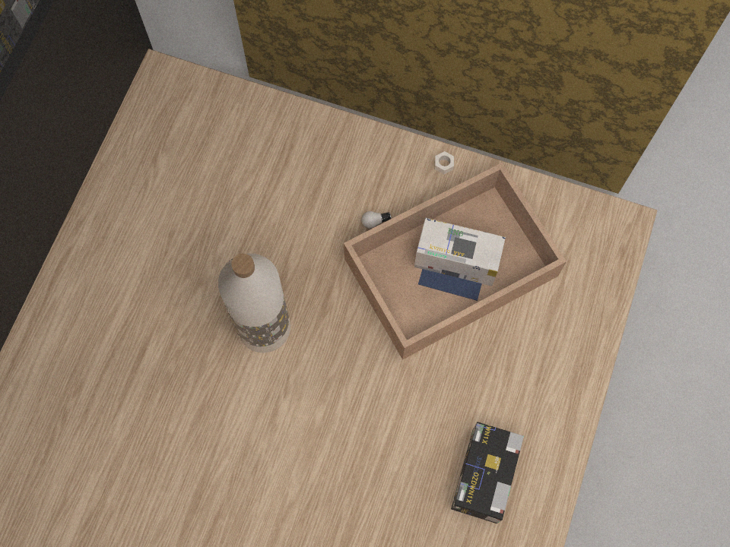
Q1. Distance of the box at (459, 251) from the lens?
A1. 159 cm

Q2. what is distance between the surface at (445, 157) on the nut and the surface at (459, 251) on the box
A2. 21 cm

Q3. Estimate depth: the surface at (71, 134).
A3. 161 cm

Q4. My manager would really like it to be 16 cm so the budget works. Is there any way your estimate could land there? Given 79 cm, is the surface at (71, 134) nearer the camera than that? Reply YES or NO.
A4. NO

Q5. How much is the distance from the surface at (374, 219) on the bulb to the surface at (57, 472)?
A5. 65 cm

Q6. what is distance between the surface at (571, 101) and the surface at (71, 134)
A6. 108 cm

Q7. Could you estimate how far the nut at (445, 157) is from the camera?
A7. 172 cm

